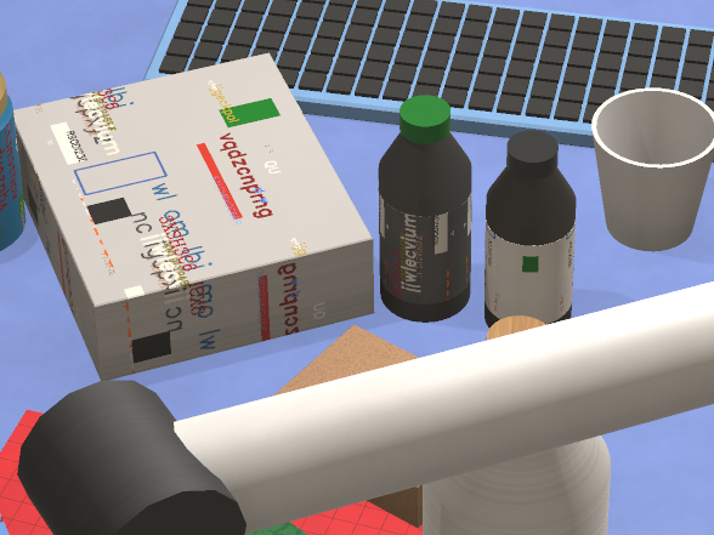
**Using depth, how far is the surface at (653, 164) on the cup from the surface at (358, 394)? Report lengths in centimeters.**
85.9 cm

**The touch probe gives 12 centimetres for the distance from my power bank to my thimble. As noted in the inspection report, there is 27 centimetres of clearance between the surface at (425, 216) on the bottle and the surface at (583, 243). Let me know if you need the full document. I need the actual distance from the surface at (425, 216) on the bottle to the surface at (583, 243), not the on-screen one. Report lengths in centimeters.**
27 cm

